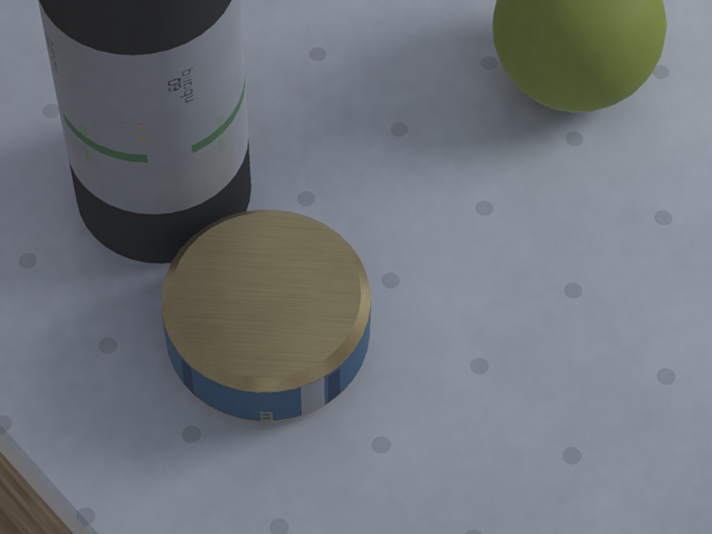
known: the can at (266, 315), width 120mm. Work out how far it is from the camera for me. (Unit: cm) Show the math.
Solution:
Actual size ≈ 12.0 cm (given)
Opposite edges: (162, 315), (370, 315)
Size in the image = 370 - 162 = 208 px
Focal length ≈ 2170 px
Distance = focal length × actual size / size in the image = 2170 × 12.0 / 208 = 125.2 cm
